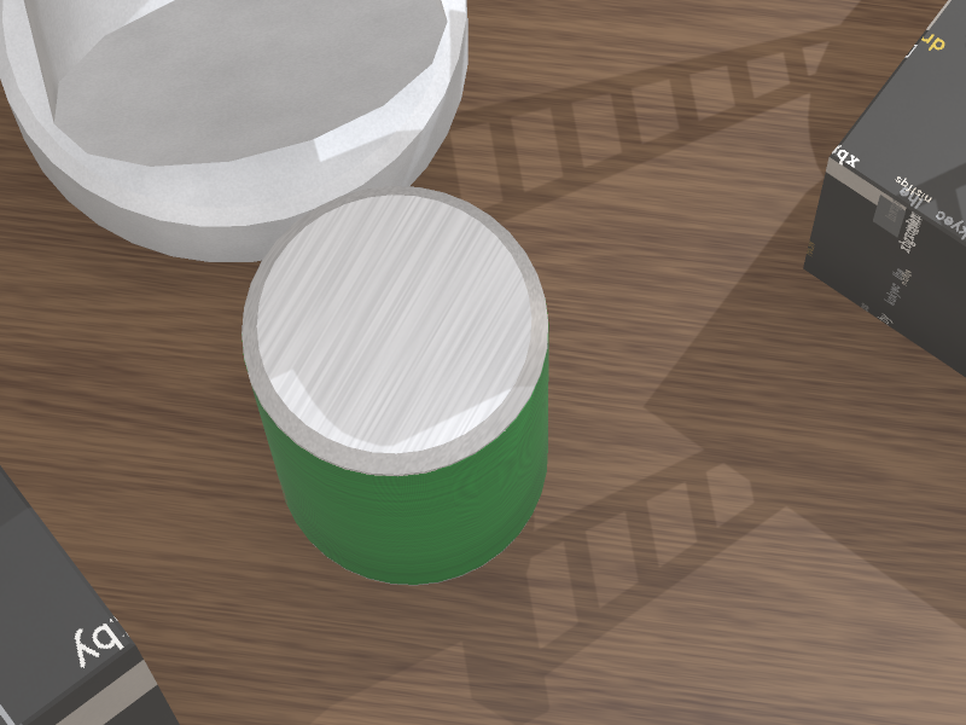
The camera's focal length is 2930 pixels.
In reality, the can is 7.1 centimetres wide.
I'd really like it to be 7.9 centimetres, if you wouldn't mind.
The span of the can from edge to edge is 7.1 centimetres.
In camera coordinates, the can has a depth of 69.6 centimetres.
